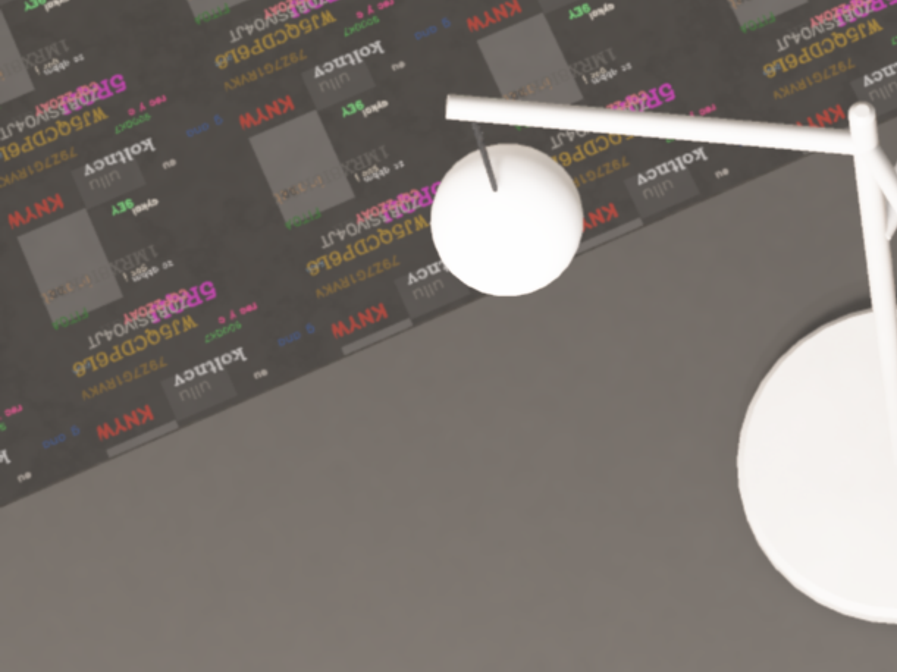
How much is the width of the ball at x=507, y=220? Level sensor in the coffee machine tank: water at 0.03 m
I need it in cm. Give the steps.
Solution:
Depth ≈ 186.0 cm
Edges: (432, 219), (582, 219)
Size in the image = 582 - 432 = 150 px
Focal length ≈ 4990 px
Physical size = depth * size in the image / focal length = 186.0 * 150 / 4990 = 5.6 cm
